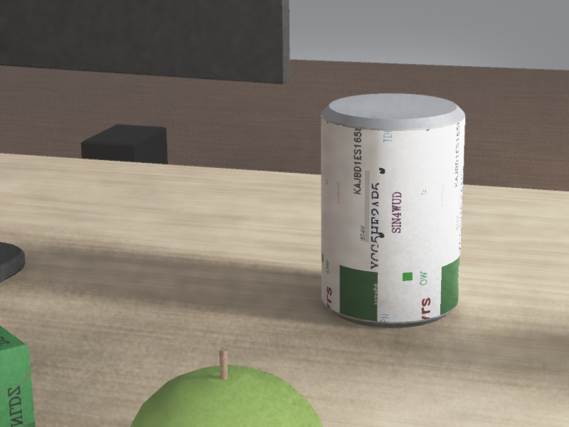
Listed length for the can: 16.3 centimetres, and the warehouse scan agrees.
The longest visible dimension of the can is 16.3 centimetres.
